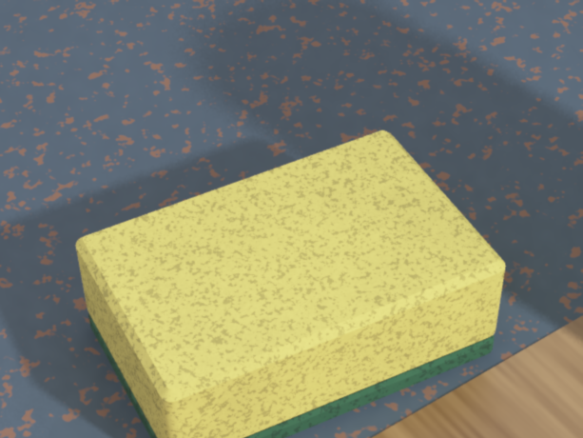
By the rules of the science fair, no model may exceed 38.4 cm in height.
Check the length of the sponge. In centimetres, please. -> 9.8
